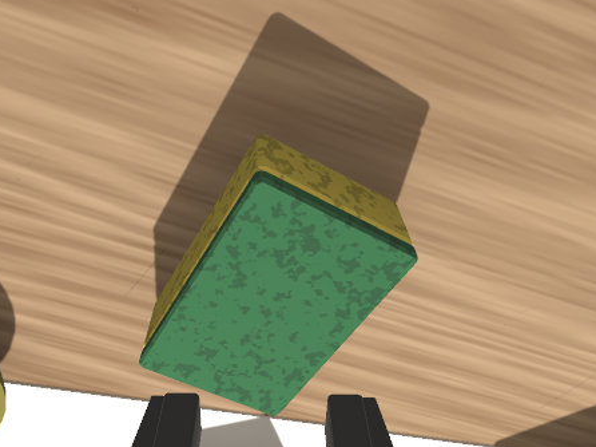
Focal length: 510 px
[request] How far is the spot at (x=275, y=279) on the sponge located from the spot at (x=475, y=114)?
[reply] approx. 82 mm
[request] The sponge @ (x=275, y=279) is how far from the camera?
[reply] approx. 157 mm
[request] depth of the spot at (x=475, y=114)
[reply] approx. 164 mm
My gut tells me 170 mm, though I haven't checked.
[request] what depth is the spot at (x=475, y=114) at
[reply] approx. 164 mm
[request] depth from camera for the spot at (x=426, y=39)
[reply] approx. 150 mm
